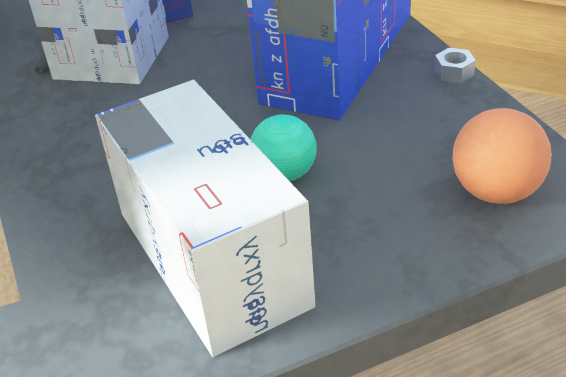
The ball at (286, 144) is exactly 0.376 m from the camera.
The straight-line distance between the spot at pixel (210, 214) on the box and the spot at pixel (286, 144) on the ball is 0.092 m.
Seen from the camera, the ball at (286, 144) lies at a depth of 0.376 m.
